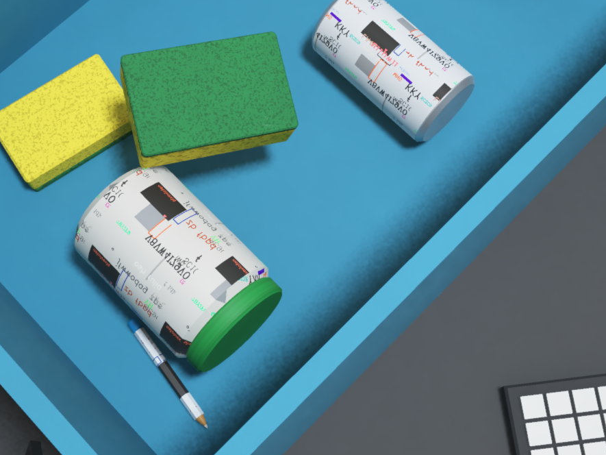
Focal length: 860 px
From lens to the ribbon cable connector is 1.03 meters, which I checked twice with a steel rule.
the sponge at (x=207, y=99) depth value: 0.592 meters
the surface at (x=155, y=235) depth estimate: 0.586 meters
